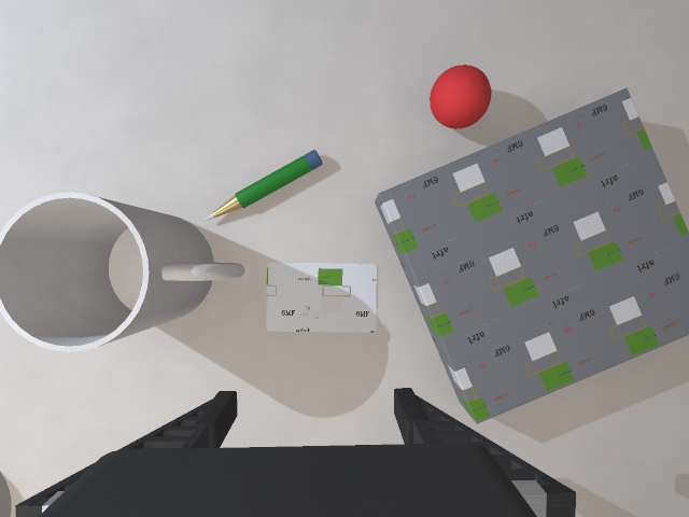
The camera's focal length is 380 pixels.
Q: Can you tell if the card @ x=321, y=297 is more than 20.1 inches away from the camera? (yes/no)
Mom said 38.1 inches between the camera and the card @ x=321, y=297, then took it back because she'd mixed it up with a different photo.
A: no
